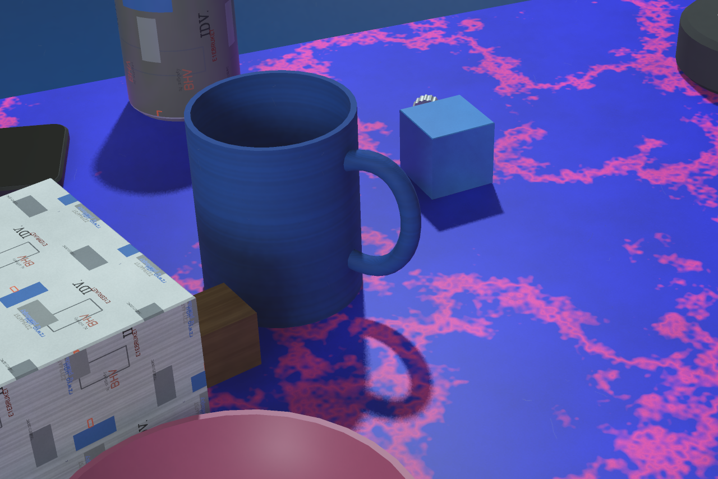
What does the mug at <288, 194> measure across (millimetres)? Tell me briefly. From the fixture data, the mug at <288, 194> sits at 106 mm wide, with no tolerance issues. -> Based on your figure, 106 mm.
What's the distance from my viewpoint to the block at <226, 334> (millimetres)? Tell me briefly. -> It's 569 mm away.
